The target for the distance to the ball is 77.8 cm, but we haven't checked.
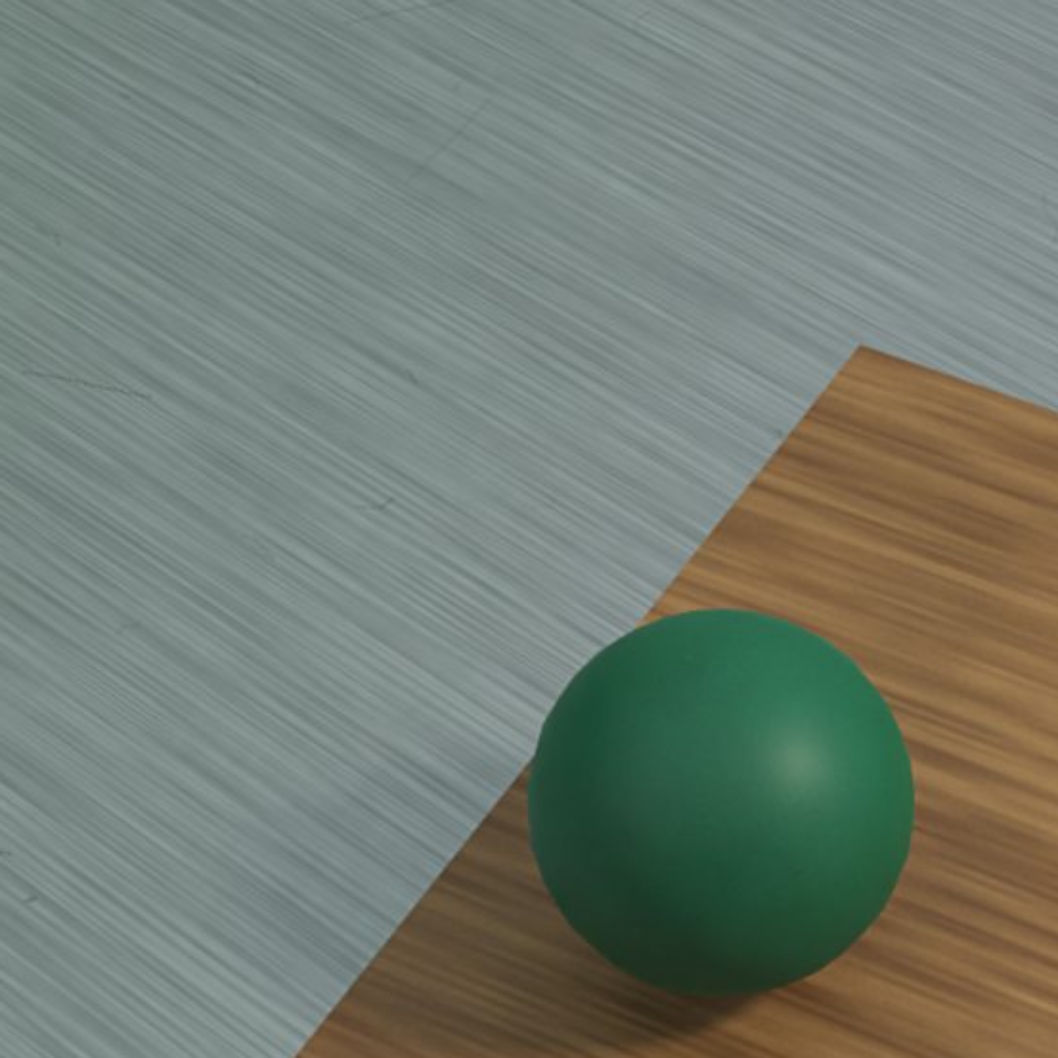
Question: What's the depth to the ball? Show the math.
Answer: Real size: about 6.5 cm
Edge pixels: (585, 938), (857, 666)
Apparent size = sqrt((857 - 585)^2 + (938 - 666)^2) = 385 px
Focal length: about 3540 px
Distance = focal length * real size / apparent size = 3540 * 6.5 / 385 = 59.8 cm
